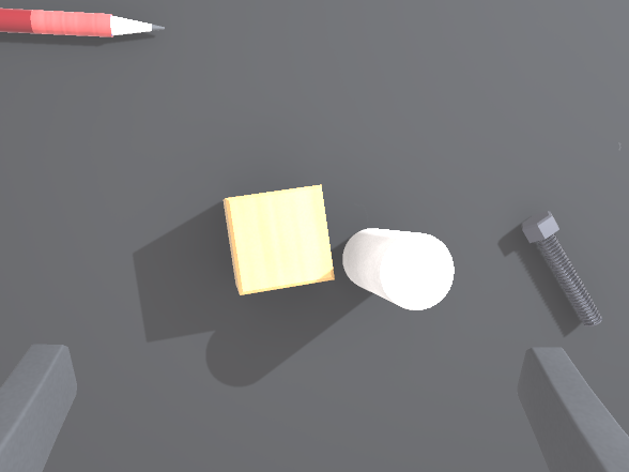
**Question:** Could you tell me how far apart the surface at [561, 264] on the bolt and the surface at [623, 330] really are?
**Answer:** 4.8 centimeters.

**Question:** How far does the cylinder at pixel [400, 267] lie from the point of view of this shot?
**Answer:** 18.1 centimeters.

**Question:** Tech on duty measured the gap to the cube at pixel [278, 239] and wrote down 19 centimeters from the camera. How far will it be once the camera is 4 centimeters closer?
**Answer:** 15 centimeters.

